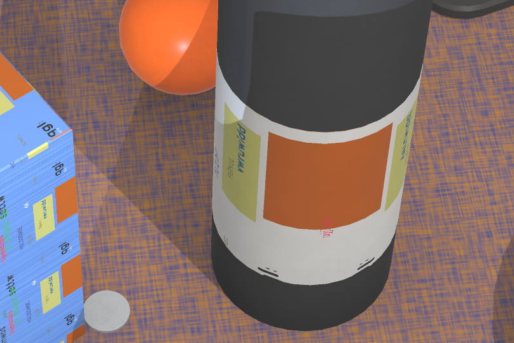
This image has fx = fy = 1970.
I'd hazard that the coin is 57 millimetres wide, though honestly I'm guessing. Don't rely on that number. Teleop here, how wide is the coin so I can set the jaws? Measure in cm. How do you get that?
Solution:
Distance from the camera: about 93.4 cm
Edge pixels: (84, 312), (129, 310)
Size in the image = sqrt((129 - 84)^2 + (312 - 310)^2) = 45 px
Actual size = distance from the camera * size in the image / focal length = 93.4 * 45 / 1970 = 2.1 cm
